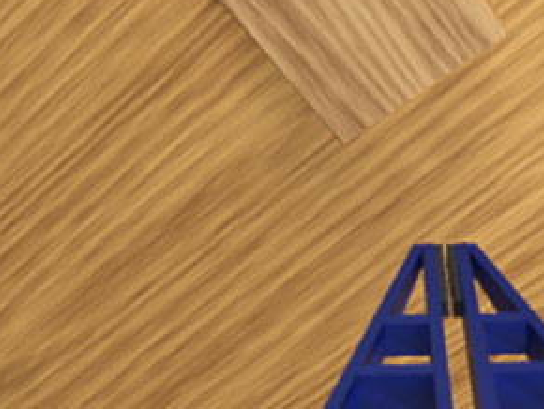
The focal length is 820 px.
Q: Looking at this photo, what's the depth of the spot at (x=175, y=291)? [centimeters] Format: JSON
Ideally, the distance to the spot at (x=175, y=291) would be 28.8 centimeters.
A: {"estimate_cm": 34.8}
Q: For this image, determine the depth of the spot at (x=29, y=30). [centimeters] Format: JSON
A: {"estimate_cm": 29.3}
